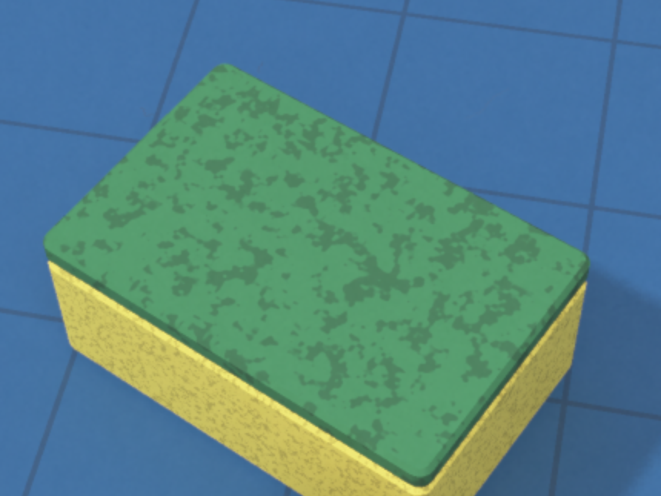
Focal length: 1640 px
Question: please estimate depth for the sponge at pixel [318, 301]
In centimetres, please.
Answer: 30.9

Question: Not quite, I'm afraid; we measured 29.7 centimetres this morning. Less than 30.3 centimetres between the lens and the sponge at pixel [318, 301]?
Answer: yes

